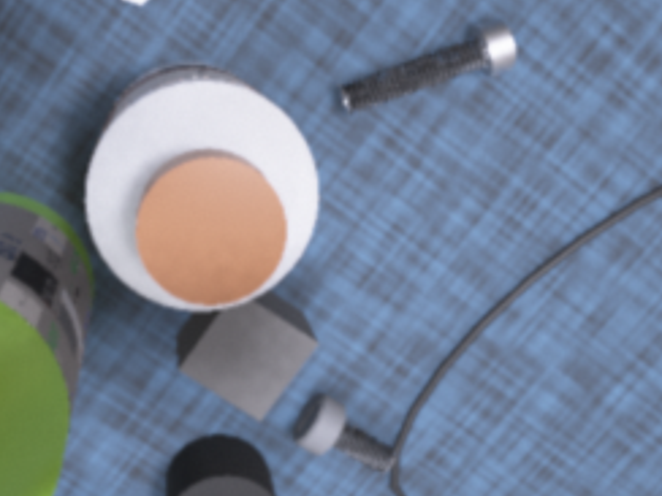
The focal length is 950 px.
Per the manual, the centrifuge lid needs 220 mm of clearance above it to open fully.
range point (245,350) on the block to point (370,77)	89 mm
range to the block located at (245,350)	279 mm
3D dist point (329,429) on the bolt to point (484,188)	91 mm
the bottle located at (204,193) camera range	184 mm
